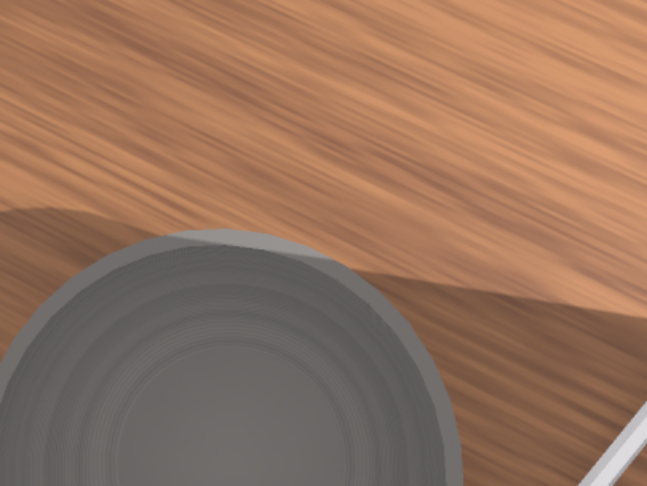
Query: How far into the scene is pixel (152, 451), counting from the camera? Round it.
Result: approximately 21 centimeters
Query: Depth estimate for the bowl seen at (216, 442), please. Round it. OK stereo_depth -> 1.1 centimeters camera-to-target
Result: About 21 centimeters, going by the photo. Is 1.1 centimeters a typo?
